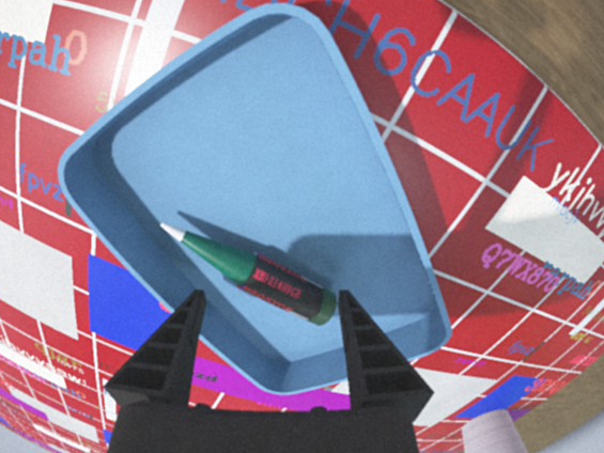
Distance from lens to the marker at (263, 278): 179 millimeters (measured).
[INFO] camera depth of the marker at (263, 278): 179 millimeters
